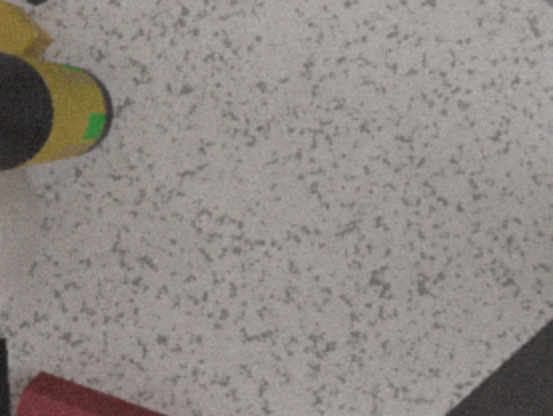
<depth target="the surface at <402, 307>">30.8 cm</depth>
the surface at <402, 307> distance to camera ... 30.8 cm
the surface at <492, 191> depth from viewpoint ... 29.9 cm
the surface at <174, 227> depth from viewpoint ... 30.7 cm
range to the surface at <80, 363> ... 31.8 cm
